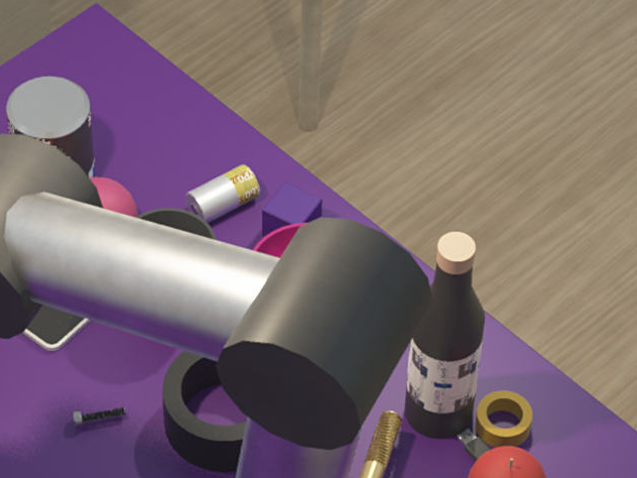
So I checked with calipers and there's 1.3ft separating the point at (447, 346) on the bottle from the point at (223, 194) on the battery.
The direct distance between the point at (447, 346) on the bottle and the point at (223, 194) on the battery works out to 1.3ft.
